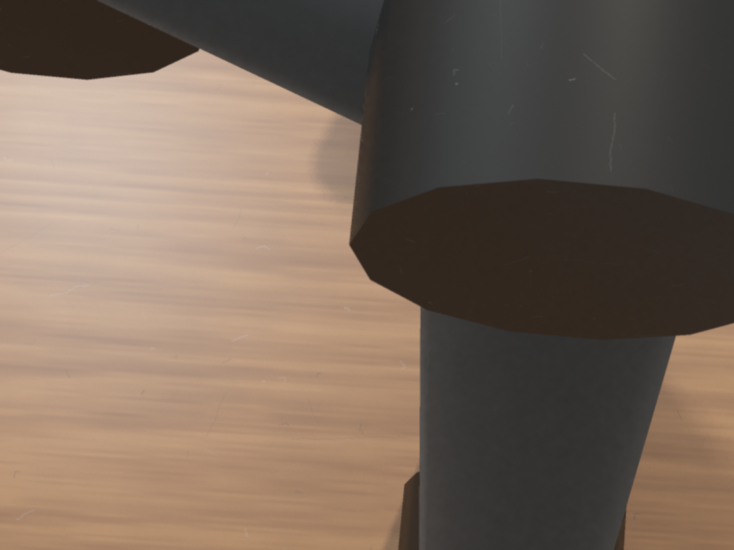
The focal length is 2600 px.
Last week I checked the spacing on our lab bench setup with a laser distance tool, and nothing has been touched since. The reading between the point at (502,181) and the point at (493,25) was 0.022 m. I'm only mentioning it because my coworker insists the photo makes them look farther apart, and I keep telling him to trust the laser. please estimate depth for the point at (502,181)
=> 0.32 m
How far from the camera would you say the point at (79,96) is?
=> 0.815 m
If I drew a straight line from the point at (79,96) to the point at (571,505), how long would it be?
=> 0.355 m
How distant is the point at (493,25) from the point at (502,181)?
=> 0.022 m
